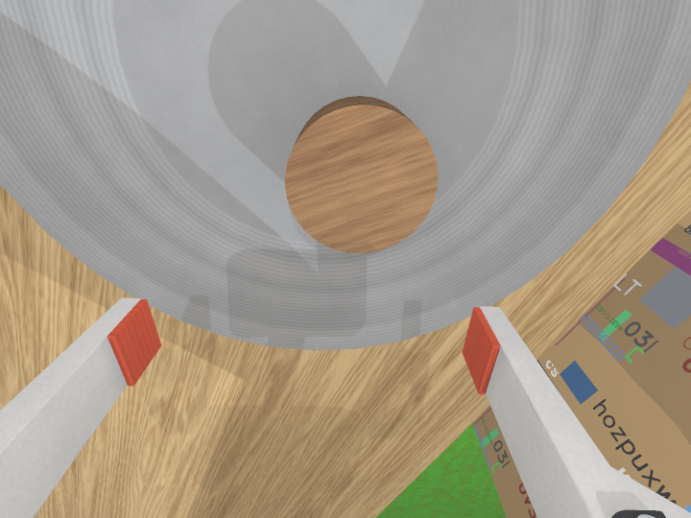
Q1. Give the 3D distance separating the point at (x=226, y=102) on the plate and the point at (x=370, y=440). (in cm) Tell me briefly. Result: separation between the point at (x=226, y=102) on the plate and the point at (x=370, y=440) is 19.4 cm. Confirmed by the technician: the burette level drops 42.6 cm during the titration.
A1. 19.4 cm, as you mentioned.

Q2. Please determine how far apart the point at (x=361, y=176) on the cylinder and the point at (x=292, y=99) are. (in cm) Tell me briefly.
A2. 3.4 cm

